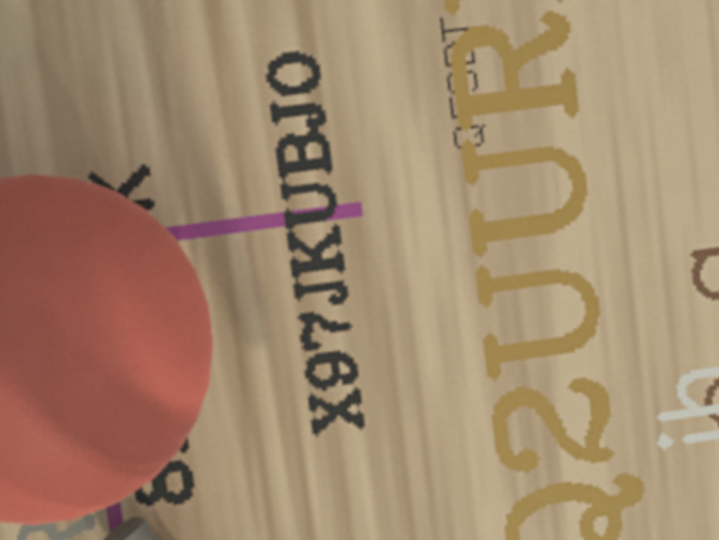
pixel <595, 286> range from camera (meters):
0.213
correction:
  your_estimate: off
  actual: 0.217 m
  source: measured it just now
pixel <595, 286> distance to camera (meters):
0.217
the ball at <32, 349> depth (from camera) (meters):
0.148
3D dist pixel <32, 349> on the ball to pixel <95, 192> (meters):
0.031
